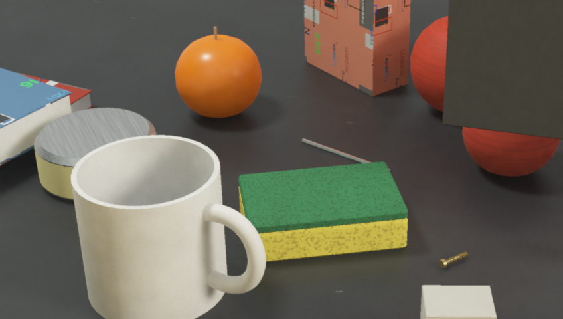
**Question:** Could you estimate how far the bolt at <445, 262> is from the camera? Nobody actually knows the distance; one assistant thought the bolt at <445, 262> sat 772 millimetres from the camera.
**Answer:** 627 millimetres

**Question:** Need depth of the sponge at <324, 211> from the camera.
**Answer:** 638 millimetres

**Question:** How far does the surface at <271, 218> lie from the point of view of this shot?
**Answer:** 633 millimetres

